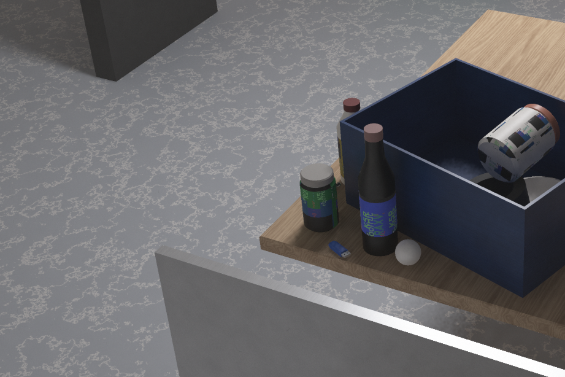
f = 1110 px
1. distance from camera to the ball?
1.8 m.
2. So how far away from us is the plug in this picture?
1.85 m.
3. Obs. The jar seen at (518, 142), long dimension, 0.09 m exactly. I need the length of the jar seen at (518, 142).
0.09 m.
